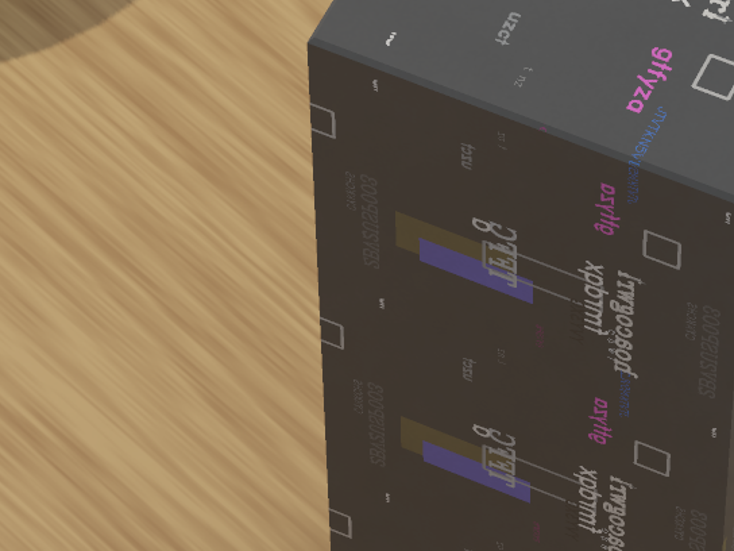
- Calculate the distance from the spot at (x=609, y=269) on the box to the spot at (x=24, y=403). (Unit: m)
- About 0.223 m apart.
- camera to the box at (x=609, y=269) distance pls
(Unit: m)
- Around 0.759 m.
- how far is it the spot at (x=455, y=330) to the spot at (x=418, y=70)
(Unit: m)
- Around 0.061 m, point to point.
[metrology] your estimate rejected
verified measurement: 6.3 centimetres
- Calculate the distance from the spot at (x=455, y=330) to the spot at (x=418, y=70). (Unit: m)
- 0.063 m, as you mentioned.
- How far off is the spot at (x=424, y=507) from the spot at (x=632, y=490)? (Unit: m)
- 0.048 m
